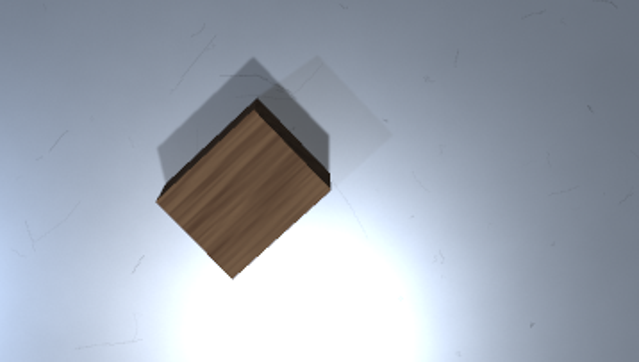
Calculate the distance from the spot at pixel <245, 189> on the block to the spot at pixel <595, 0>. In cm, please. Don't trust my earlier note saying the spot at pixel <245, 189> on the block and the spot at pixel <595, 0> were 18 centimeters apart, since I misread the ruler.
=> 13.7
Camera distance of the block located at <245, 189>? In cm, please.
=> 35.4
